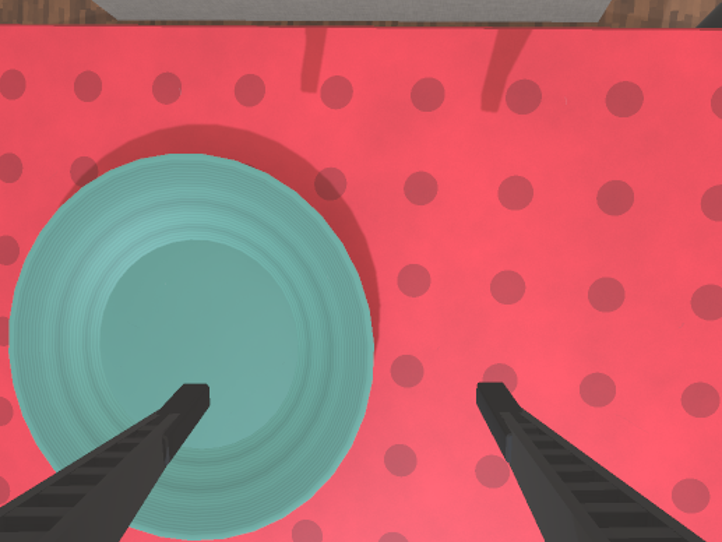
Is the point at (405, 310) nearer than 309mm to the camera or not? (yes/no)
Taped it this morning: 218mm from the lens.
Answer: yes
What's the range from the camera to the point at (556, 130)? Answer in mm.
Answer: 209mm
